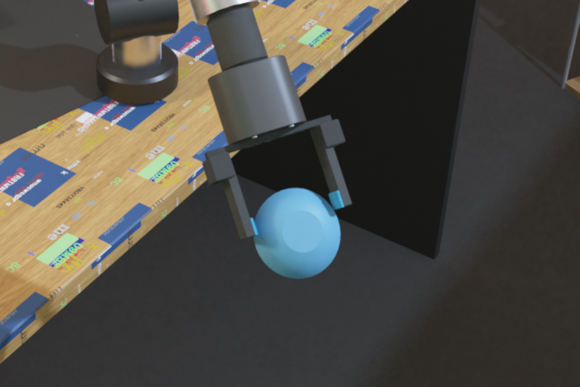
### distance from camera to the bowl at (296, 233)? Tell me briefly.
Roughly 42 inches from the viewpoint.

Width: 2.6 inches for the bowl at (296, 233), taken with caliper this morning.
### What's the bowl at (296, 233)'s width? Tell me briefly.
2.6 inches wide.

